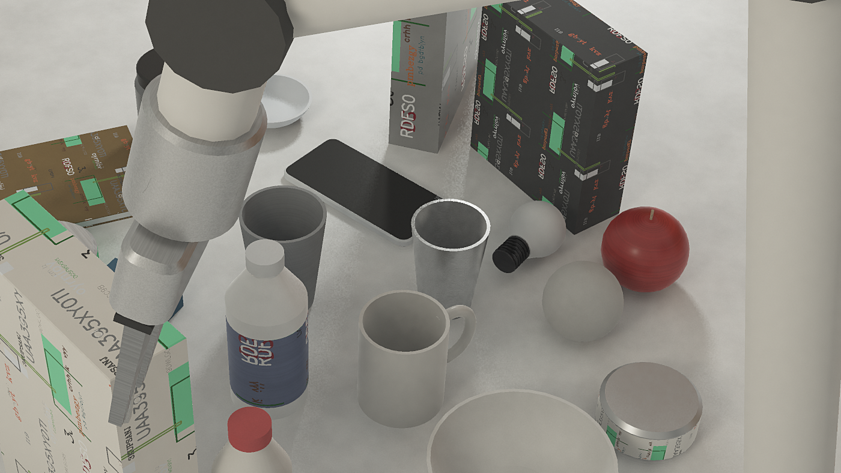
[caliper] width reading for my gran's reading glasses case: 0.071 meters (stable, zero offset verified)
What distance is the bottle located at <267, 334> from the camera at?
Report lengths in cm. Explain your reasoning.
Real span: about 6.5 cm
Endpoints: (226, 332), (308, 327)
Span in the image = sqrt((308 - 226)^2 + (332 - 327)^2) = 82 px
Focal length: about 1460 px
Depth = focal length * real span / span in the image = 1460 * 6.5 / 82 = 115.7 cm
